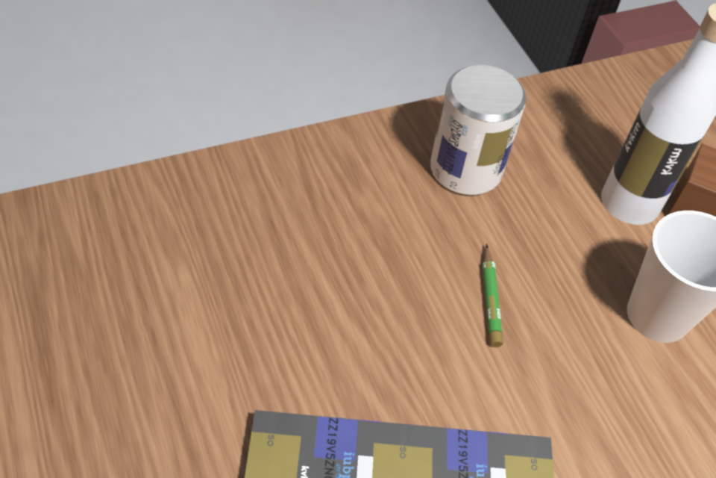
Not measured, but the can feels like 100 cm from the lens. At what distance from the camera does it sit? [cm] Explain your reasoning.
Real span ≈ 7.2 cm
Endpoints: (439, 118), (513, 141)
Span in pixels = sqrt((513 - 439)^2 + (141 - 118)^2) = 77 px
Focal length ≈ 850 px
Depth = focal length * real span / span in pixels = 850 * 7.2 / 77 = 79.5 cm
